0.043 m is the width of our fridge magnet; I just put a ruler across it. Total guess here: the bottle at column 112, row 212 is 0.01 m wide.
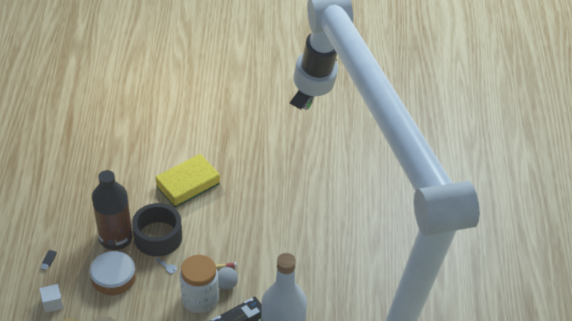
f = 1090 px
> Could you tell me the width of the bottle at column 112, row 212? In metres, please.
0.06 m
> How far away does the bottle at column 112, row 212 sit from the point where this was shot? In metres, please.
2.02 m
